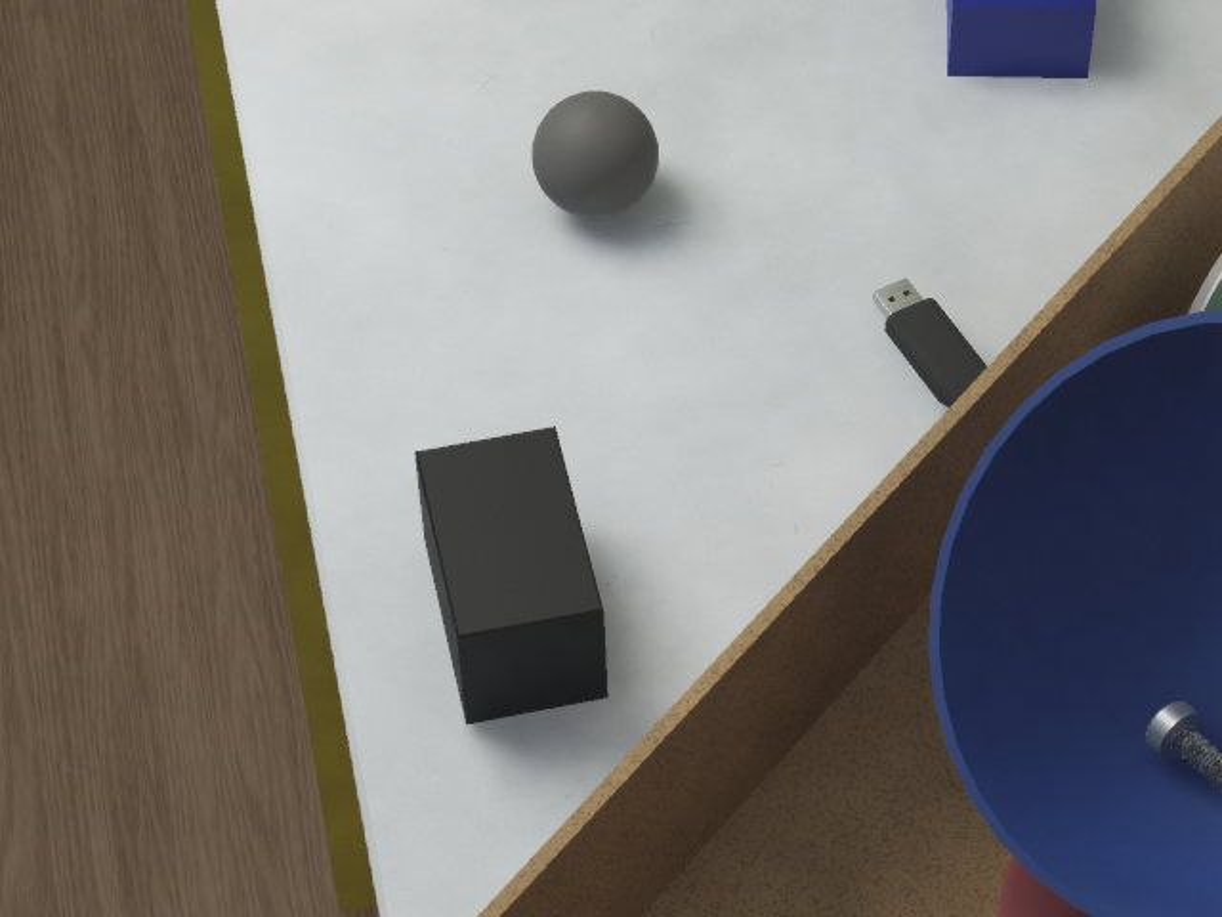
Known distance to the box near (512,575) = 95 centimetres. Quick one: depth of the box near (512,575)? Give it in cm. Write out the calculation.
Depth = 95.0 cm (from the question)
So the depth is 95.0 cm.
